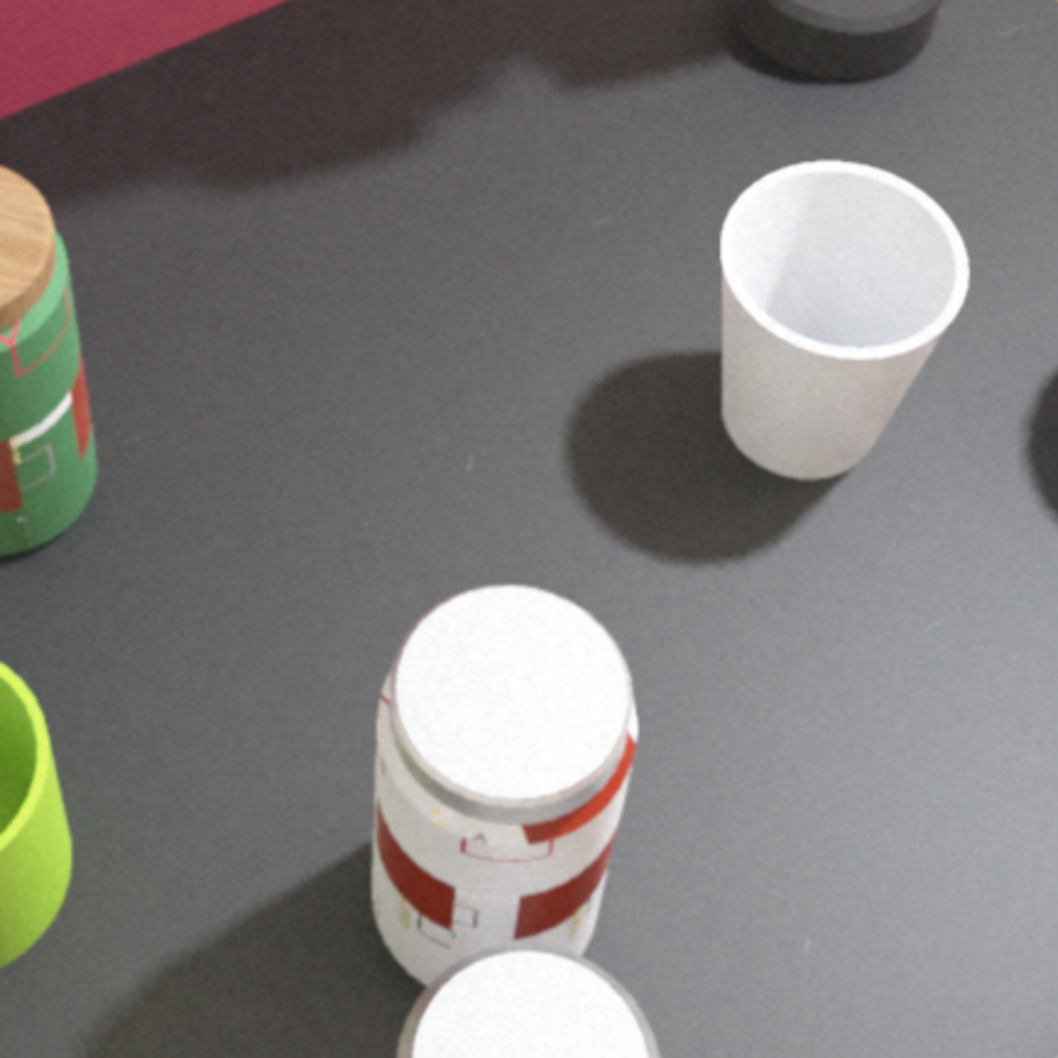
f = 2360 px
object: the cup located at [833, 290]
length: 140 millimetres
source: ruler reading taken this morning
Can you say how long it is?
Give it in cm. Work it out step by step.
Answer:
Actual span = 14.0 cm (as stated)
There's nothing to calculate: the length is 14.0 cm.
